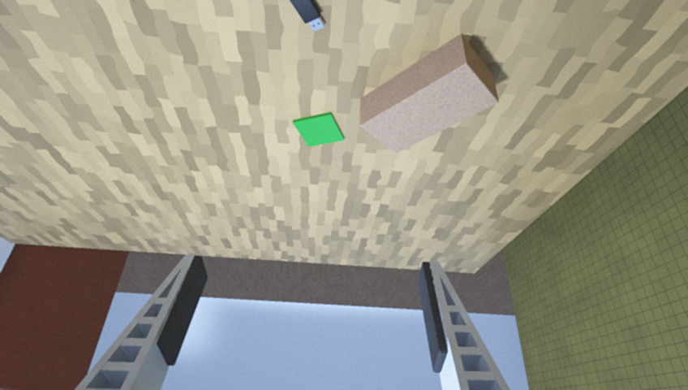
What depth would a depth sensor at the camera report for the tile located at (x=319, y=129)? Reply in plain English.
Looks like 501 mm.
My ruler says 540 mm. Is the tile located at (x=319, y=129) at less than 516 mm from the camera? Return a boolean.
false
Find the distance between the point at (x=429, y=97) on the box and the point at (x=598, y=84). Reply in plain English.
It comes to 214 mm.
